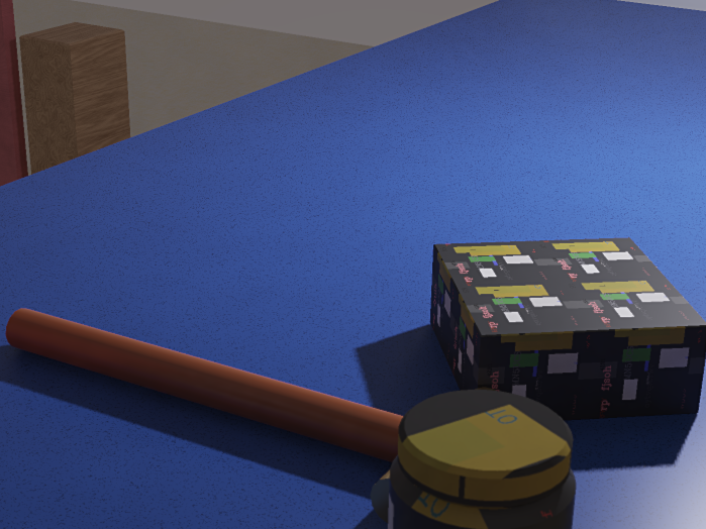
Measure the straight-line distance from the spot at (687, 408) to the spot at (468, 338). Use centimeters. 13.2 cm.
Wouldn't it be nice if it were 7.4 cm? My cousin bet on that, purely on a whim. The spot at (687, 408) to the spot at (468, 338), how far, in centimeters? 13.2 cm.
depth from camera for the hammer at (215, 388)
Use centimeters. 72.2 cm.
